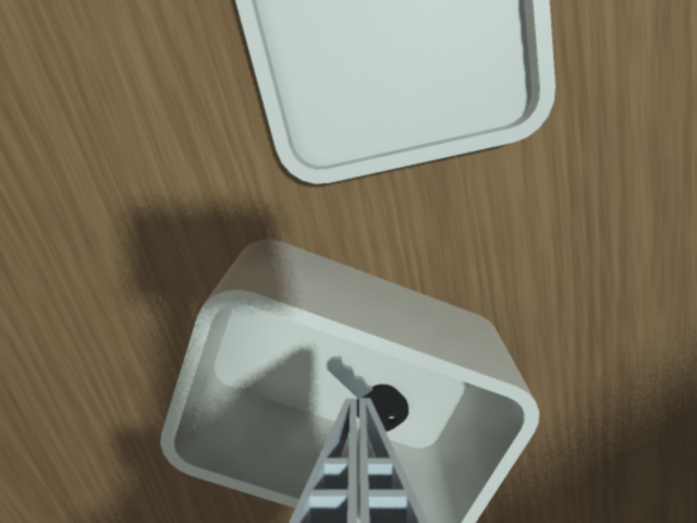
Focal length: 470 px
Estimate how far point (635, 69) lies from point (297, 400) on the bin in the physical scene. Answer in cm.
20.3 cm
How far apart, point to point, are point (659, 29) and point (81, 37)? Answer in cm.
21.8 cm
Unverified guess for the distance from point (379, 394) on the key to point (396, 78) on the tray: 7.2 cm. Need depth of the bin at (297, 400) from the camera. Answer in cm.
23.5 cm
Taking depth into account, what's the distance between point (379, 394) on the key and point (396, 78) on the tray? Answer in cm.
14.2 cm
